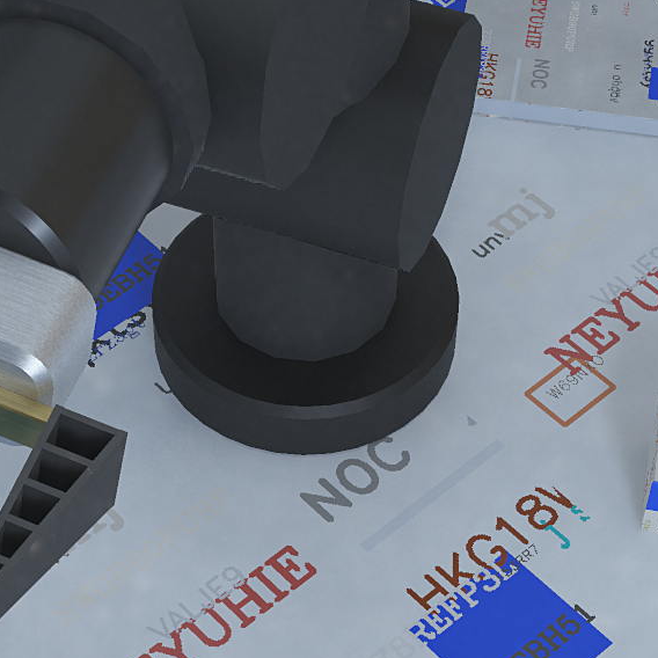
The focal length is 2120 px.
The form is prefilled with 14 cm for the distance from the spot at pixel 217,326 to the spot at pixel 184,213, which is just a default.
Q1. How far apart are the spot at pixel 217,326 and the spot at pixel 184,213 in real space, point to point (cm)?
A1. ~10.8 cm

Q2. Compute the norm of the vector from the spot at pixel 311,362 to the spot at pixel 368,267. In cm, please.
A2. ~5.9 cm

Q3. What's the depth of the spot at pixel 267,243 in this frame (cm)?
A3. ~89.8 cm

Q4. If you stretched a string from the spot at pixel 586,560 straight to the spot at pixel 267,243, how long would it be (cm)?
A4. ~19.8 cm

